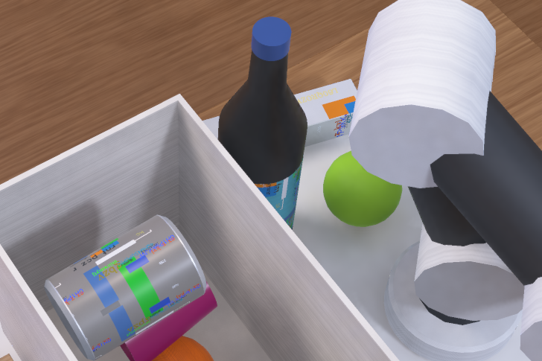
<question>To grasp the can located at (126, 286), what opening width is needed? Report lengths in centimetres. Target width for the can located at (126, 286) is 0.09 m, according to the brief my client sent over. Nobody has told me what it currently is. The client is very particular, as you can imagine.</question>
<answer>7.2 cm</answer>
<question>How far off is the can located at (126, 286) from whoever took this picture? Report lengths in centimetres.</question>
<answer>87.5 cm</answer>
